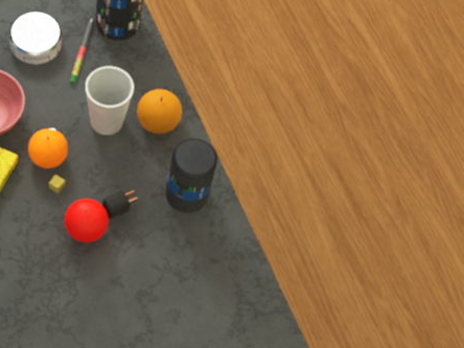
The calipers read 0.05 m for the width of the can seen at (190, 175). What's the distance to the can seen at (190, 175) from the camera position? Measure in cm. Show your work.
True size = 5.0 cm (given)
Endpoints: (169, 171), (211, 179)
Apparent size = sqrt((211 - 169)^2 + (179 - 171)^2) = 43 px
Focal length: about 1150 px
Distance from the camera = focal length * true size / apparent size = 1150 * 5.0 / 43 = 133.7 cm
